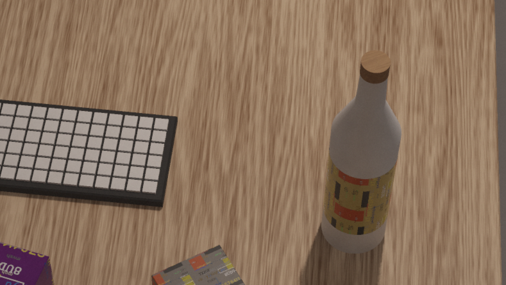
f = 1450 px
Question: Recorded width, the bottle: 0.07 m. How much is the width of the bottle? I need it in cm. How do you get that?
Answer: Real size = 7.0 cm (given)
There's nothing to calculate: the width is 7.0 cm.
